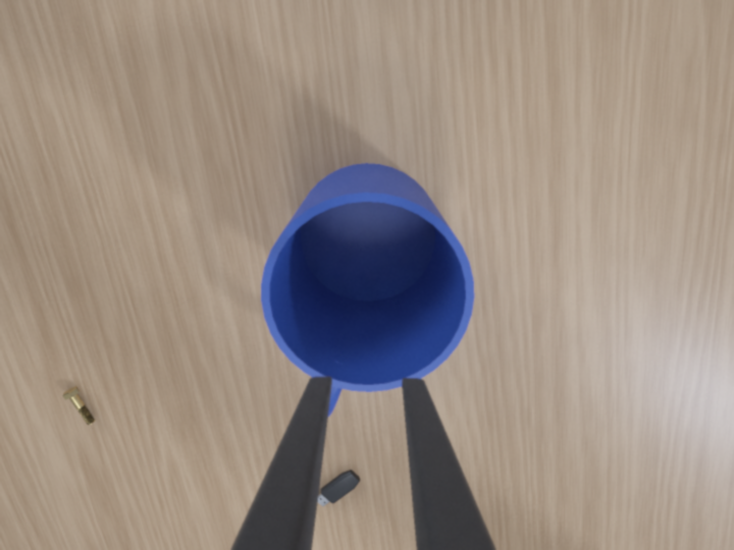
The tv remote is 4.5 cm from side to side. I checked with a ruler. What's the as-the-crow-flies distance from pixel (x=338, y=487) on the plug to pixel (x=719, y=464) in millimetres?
Close to 235 mm.
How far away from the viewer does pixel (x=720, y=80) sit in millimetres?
It's 238 mm away.
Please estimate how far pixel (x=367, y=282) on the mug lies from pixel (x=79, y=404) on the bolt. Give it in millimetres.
Approximately 183 mm.
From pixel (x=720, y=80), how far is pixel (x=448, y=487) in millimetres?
My estimate is 248 mm.
